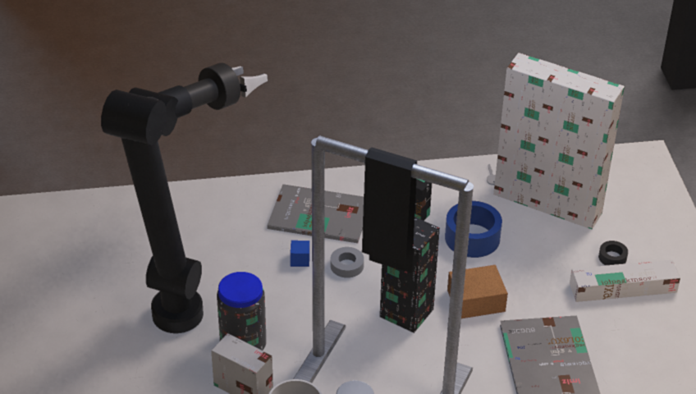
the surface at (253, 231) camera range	2.71 m
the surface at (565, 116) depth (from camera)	2.59 m
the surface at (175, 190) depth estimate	2.8 m
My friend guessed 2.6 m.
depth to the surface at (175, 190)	2.8 m
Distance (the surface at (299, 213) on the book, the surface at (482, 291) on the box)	0.4 m
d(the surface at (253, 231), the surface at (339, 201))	0.18 m
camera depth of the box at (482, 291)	2.54 m
